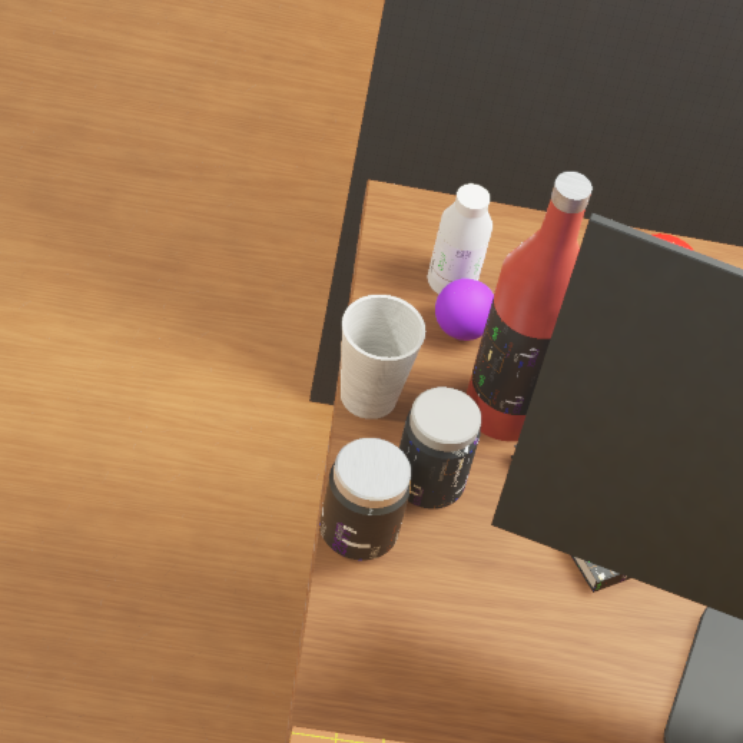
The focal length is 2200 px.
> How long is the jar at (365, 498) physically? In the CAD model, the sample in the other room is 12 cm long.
It's about 11 cm long.
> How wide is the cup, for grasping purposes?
It measures about 6 cm.
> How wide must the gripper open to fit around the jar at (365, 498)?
7 cm, roughly.
